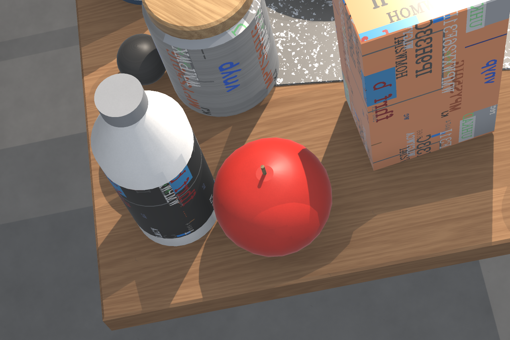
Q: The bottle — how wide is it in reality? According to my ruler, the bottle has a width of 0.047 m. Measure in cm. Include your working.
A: Real span: about 4.7 cm (given)
There's nothing to calculate: the width is 4.7 cm.
